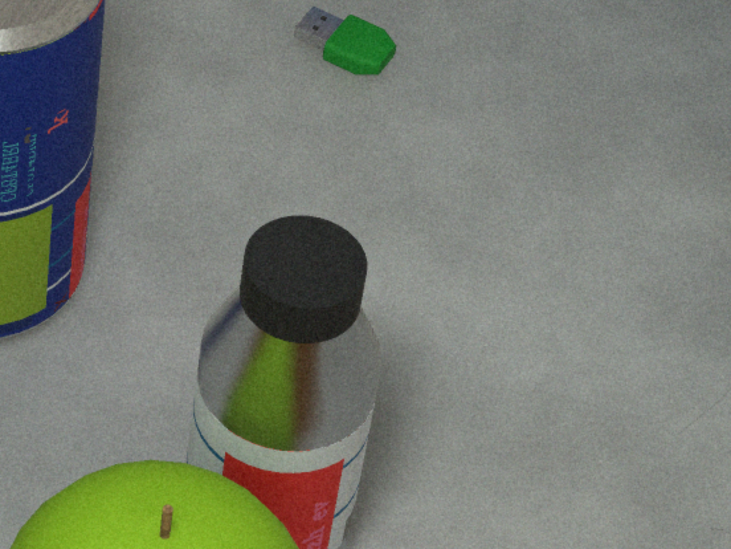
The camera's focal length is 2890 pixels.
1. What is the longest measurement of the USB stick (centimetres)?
3.1
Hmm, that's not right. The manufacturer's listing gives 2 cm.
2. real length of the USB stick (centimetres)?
2
